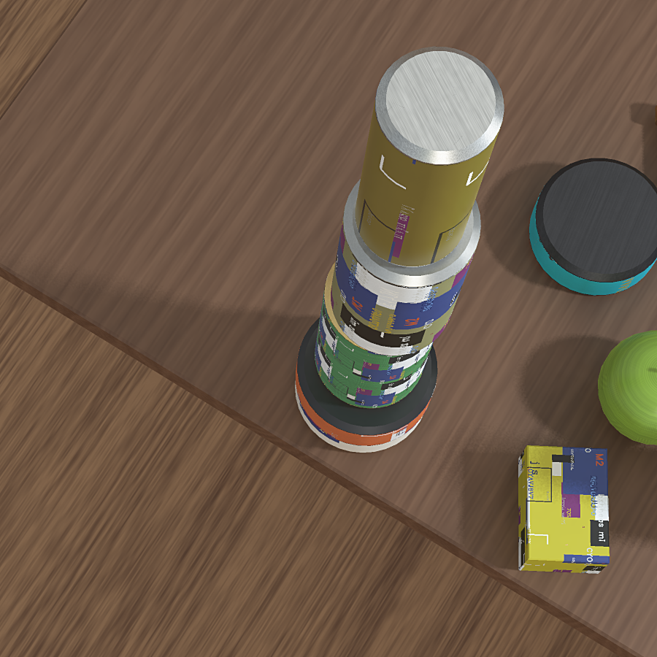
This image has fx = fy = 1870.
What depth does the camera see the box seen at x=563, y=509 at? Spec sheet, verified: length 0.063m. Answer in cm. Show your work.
True size = 6.3 cm (as stated)
Edges: (563, 447), (563, 571)
Size in pixels = 571 - 447 = 124 px
Distance = focal length × true size / size in pixels = 1870 × 6.3 / 124 = 95.0 cm
